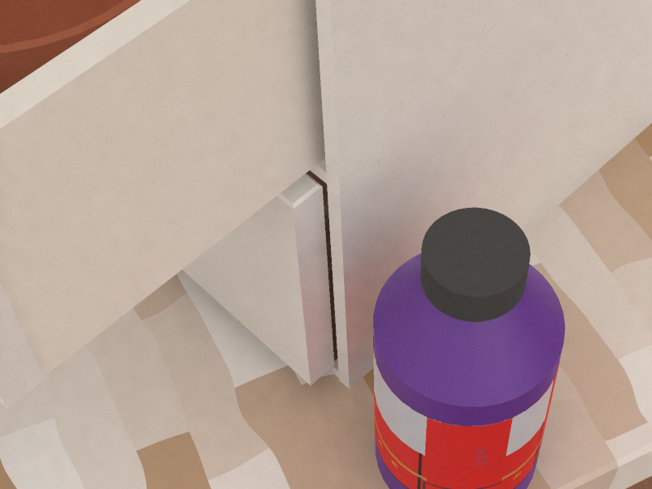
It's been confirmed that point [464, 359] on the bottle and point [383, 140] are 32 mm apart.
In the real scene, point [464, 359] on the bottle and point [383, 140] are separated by 32 mm, point to point.
